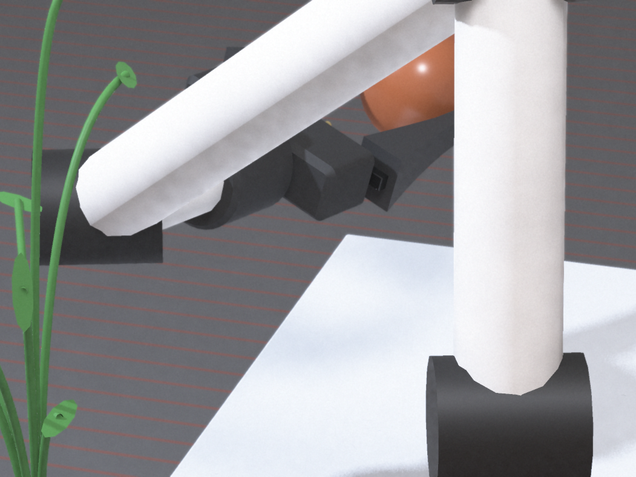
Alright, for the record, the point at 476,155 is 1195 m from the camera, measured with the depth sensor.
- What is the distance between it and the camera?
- That 1195 m doesn't fit this picture. I'd estimate 1195 millimeters.
